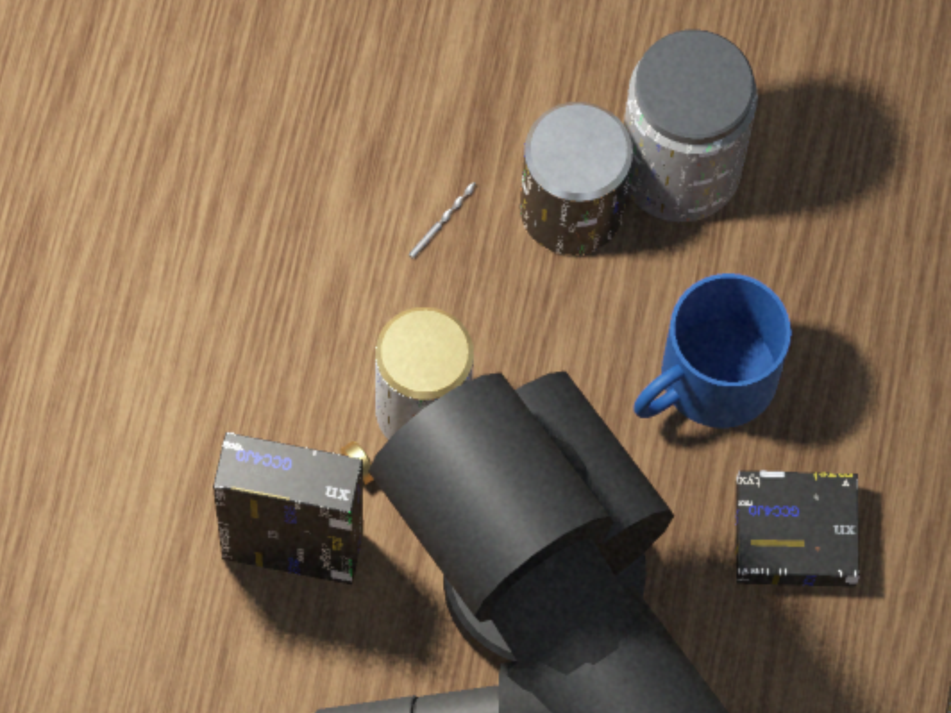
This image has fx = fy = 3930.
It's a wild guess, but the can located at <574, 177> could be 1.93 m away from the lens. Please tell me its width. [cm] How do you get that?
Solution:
Distance from the camera: about 269.3 cm
Opposite edges: (522, 173), (629, 183)
Apparent size = sqrt((629 - 522)^2 + (183 - 173)^2) = 107 px
True size = distance from the camera * apparent size / focal length = 269.3 * 107 / 3930 = 7.3 cm
